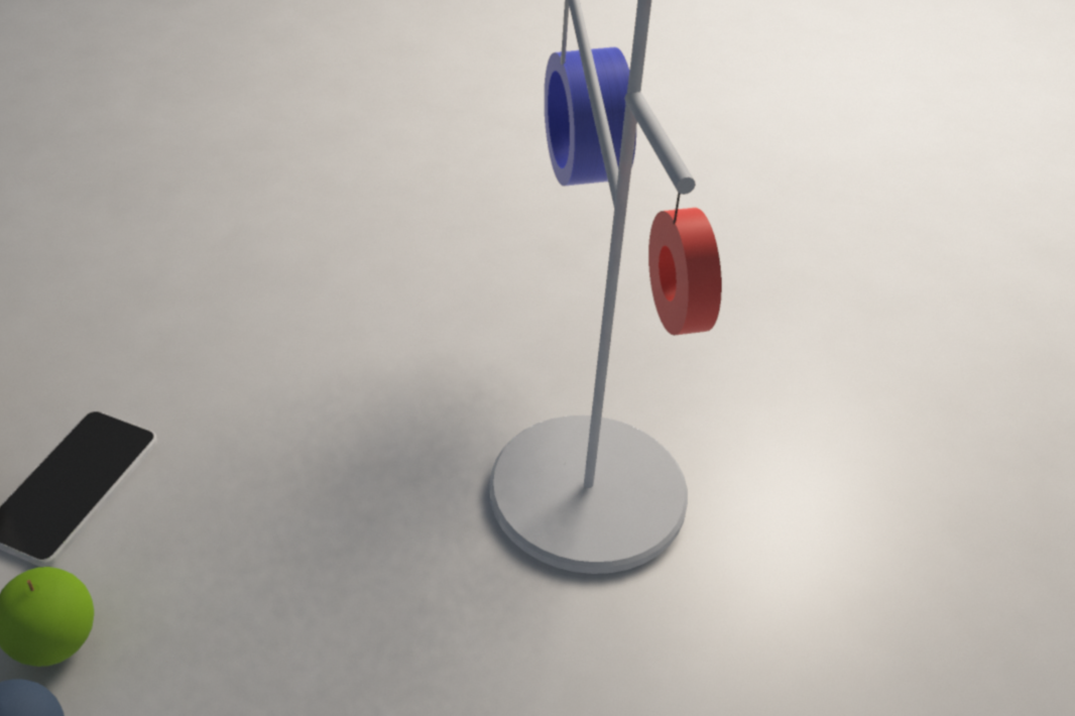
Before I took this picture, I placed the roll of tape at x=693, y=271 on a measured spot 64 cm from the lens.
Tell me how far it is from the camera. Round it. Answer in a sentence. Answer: Seen from the camera, the roll of tape at x=693, y=271 lies at a depth of 64 cm.
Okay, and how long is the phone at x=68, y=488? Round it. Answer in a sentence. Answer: The span of the phone at x=68, y=488 along its longest direction is 15 cm.
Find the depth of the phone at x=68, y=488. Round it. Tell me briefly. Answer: The phone at x=68, y=488 is at a depth of 97 cm.
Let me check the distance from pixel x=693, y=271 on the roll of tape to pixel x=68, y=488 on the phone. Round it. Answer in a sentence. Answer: Pixel x=693, y=271 on the roll of tape and pixel x=68, y=488 on the phone are 57 cm apart.
